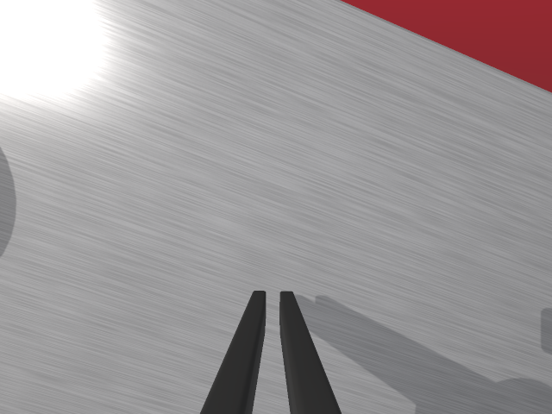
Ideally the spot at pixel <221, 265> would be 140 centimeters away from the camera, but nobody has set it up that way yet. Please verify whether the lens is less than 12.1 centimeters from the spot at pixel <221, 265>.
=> No
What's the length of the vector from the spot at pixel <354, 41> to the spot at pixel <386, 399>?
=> Around 20 centimeters
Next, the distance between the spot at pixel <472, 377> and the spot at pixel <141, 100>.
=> Around 24.1 centimeters
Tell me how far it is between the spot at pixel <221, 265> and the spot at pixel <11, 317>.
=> Around 11.8 centimeters
